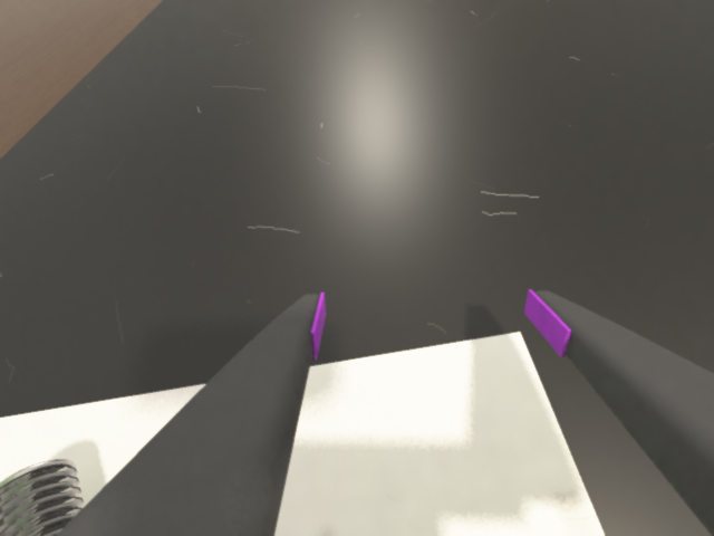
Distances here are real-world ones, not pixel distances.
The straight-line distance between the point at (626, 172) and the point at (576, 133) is 36 millimeters.
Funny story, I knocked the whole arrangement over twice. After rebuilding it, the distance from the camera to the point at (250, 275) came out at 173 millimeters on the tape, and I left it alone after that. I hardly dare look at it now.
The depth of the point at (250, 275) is 173 millimeters.
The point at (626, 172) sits 182 millimeters from the camera.
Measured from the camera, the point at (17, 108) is 1897 millimeters away.
